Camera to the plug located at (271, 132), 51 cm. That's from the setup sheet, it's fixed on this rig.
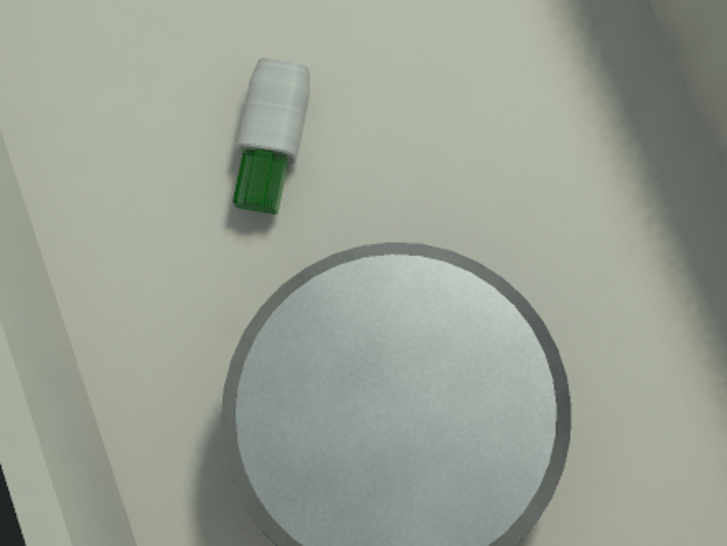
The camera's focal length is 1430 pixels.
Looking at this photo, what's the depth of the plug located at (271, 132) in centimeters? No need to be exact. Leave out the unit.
51
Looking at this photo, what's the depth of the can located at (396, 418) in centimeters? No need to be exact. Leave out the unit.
46
